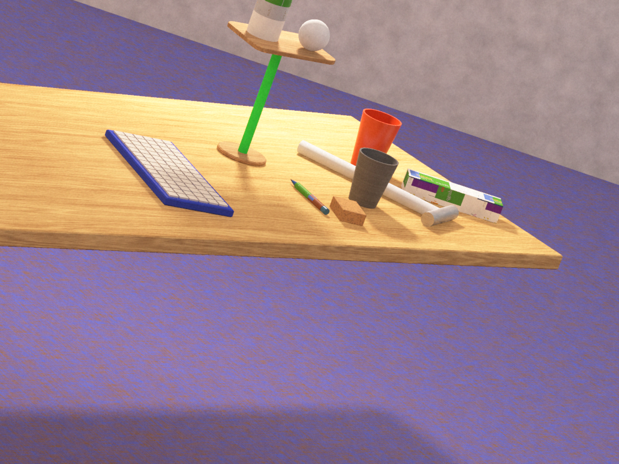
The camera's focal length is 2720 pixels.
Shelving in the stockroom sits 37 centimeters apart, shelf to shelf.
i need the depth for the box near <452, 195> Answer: 509 centimeters
